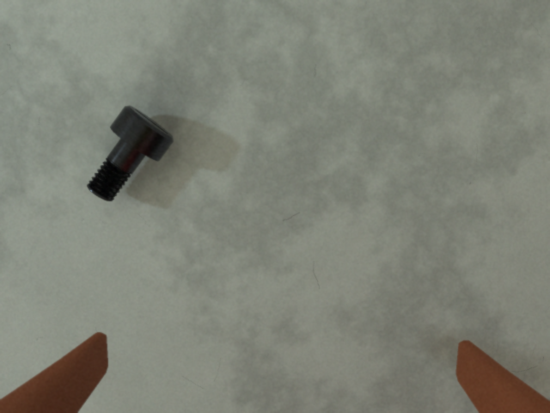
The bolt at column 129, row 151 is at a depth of 16 cm.
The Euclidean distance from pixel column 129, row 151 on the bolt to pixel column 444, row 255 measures 14 cm.
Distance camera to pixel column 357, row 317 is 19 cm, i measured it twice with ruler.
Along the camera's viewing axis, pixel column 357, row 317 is 19 cm out.
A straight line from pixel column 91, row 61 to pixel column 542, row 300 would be 22 cm long.
